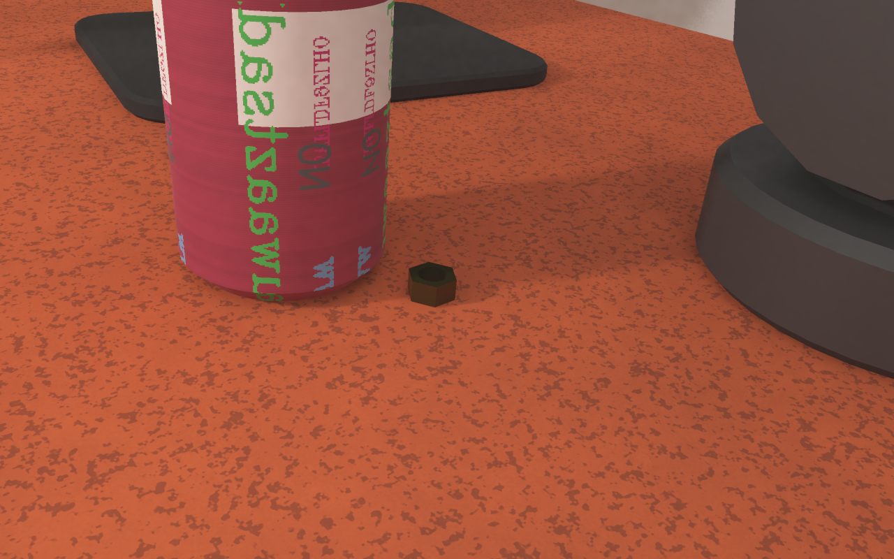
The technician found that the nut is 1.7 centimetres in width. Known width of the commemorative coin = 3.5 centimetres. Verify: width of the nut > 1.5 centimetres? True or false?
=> true
